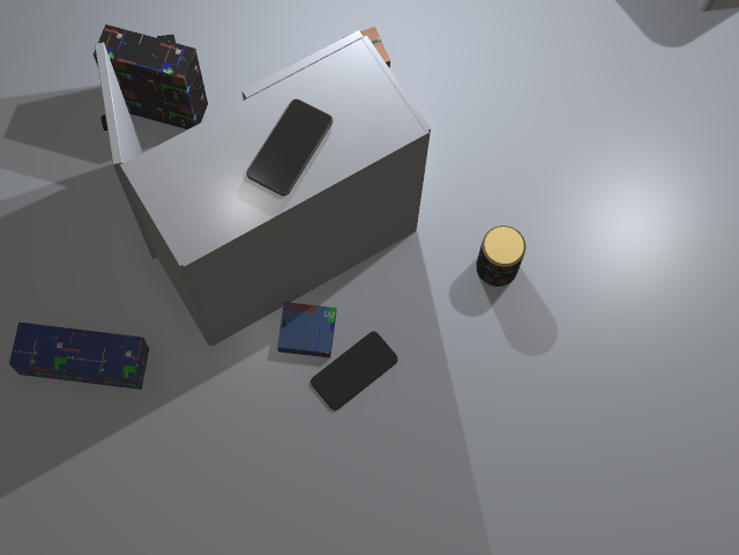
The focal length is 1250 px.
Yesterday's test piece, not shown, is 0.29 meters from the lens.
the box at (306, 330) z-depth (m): 2.1
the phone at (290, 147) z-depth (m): 1.8
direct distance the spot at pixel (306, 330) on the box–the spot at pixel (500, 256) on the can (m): 0.4
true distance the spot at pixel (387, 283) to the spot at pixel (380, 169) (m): 0.4
